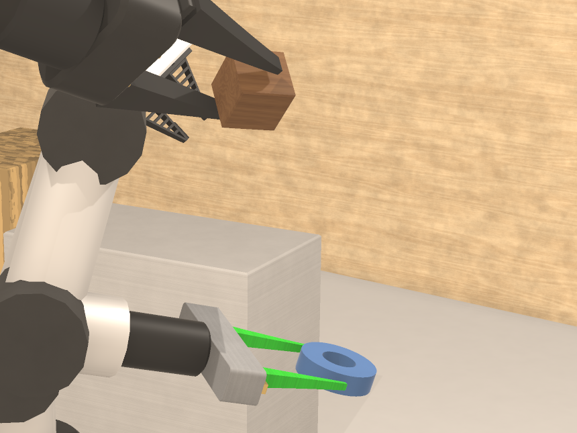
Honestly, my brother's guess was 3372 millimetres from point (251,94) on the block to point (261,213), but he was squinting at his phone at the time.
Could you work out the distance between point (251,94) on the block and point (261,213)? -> 3720 millimetres
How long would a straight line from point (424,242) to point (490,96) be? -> 522 millimetres
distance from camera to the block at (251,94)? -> 1005 millimetres
